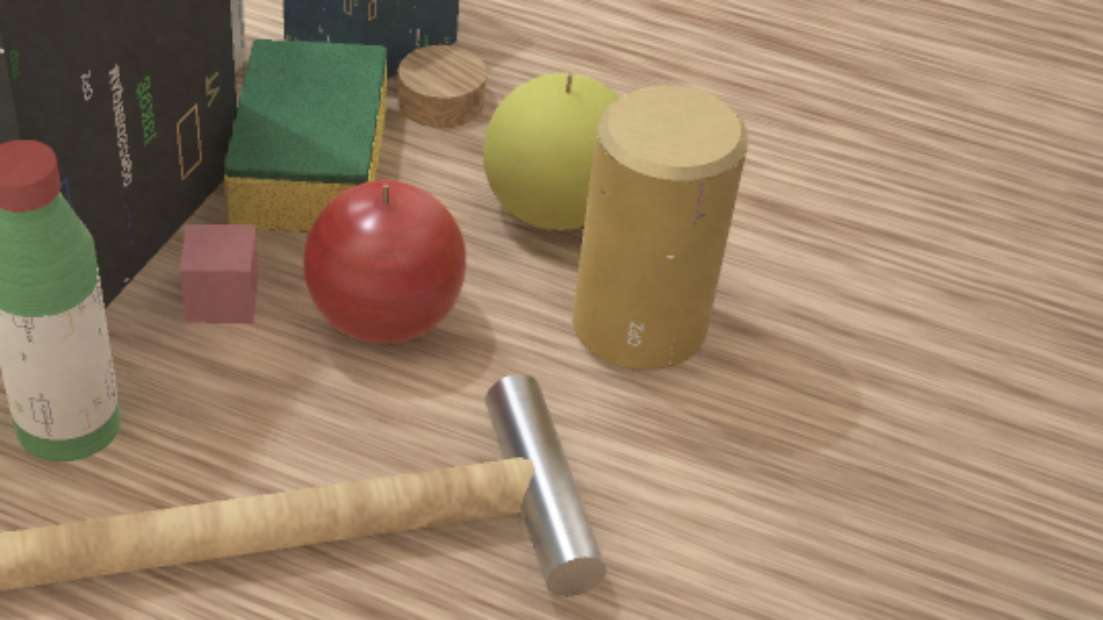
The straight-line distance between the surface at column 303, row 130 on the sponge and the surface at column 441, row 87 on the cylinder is 3.9 in.
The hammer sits 29 in from the camera.
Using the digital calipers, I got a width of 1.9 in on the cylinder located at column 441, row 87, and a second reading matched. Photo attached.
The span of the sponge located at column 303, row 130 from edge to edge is 3.2 in.
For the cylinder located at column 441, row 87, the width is 1.9 in.
